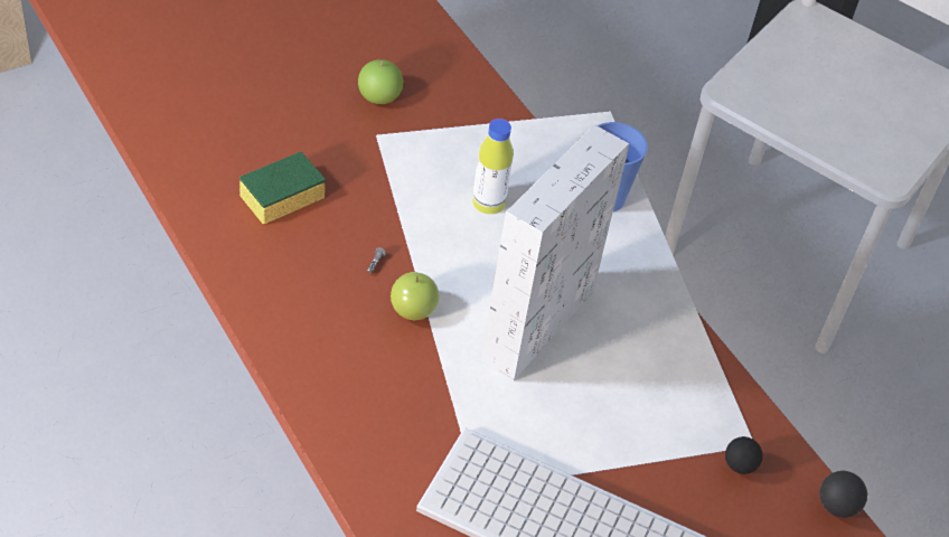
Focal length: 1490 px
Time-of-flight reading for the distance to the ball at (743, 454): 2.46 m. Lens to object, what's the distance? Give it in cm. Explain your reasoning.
Distance from the camera: about 246.0 cm (from the question)
So the depth is 246.0 cm.
